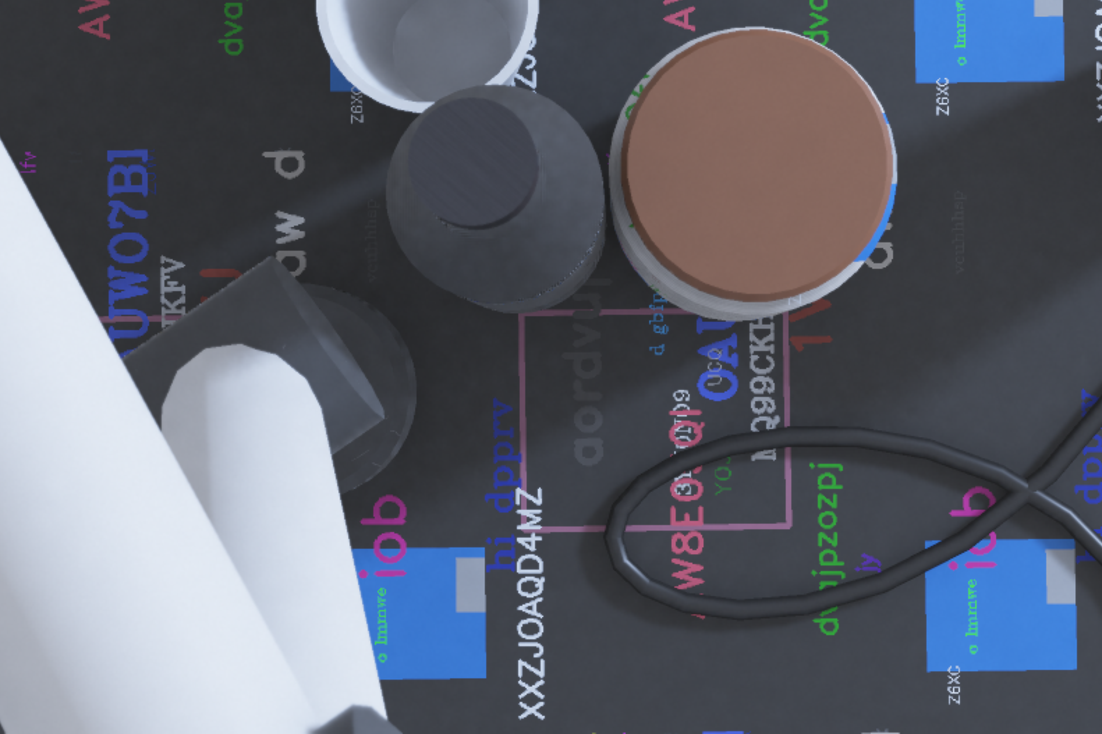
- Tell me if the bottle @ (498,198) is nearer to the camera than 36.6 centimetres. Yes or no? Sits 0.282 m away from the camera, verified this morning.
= Yes.
